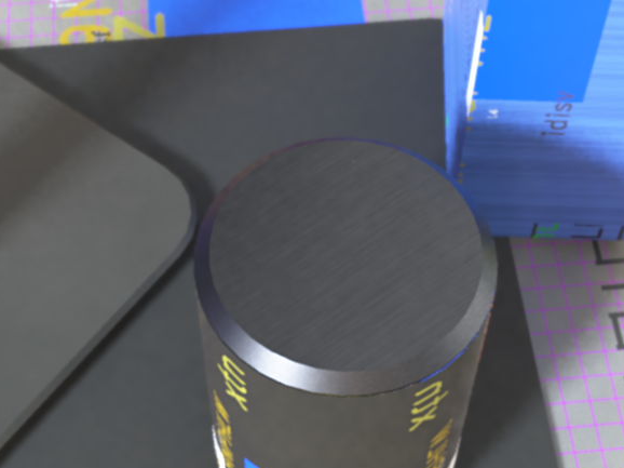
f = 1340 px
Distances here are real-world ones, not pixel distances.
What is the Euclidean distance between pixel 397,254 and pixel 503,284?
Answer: roughly 13.2cm
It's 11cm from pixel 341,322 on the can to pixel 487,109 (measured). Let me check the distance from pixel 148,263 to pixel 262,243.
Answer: roughly 11.8cm
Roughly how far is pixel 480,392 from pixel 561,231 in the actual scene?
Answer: roughly 6.4cm
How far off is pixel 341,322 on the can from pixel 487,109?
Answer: 11cm
